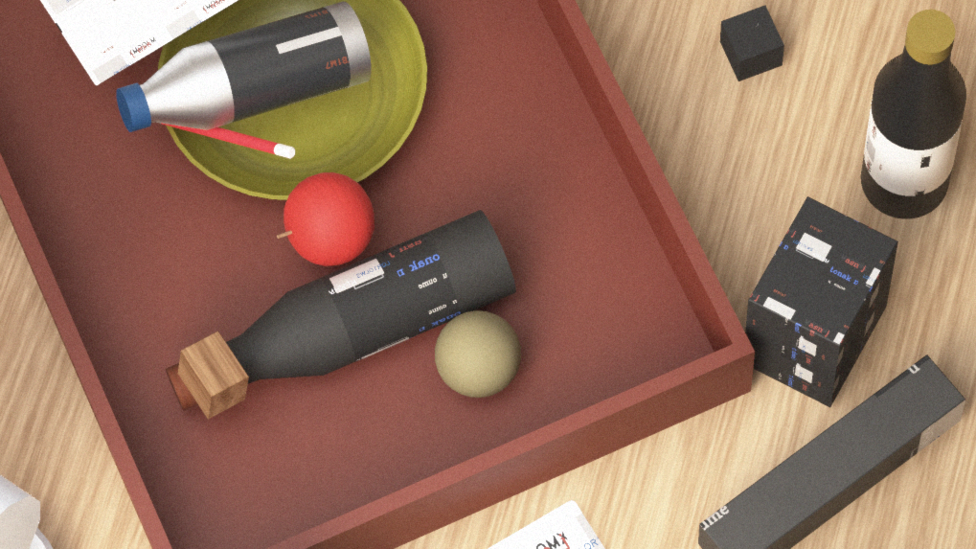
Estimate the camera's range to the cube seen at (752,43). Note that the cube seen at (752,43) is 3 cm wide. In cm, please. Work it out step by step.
Real size ≈ 3.0 cm (from the question)
Opposite edges: (725, 53), (778, 33)
Size in the image = √((778 − 725)² + (53 − 33)²) = 57 px
Focal length ≈ 3690 px
Distance = focal length × real size / size in the image = 3690 × 3.0 / 57 = 194.2 cm
